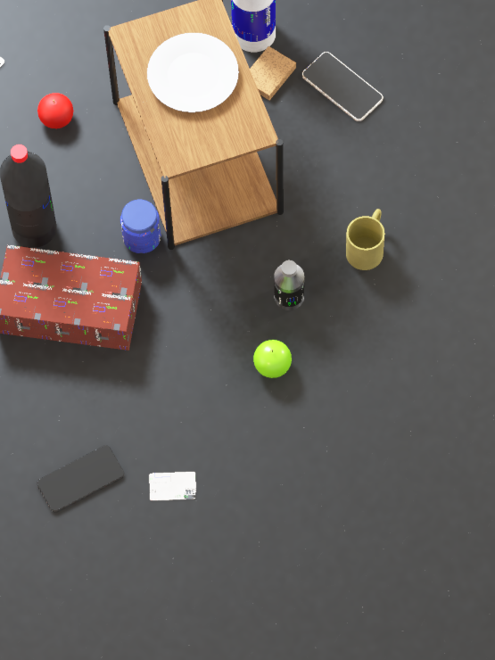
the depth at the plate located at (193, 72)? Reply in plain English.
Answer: In camera coordinates, the plate located at (193, 72) has a depth of 16 feet.
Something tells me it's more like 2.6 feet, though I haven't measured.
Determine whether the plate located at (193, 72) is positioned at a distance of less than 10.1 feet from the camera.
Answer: no
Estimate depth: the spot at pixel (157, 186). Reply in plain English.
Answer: The distance from the camera to the spot at pixel (157, 186) is 16.7 feet.
